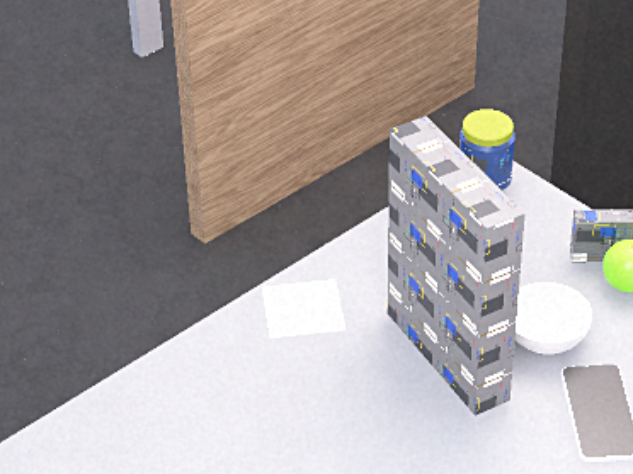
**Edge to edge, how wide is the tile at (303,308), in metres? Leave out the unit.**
0.1

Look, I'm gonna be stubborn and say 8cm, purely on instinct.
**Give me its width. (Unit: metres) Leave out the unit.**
0.1

